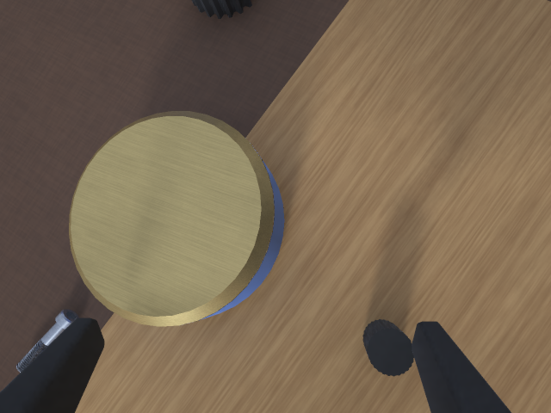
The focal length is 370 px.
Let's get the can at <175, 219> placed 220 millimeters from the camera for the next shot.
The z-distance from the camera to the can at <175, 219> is 137 millimeters.
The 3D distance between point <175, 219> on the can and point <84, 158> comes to 86 millimeters.
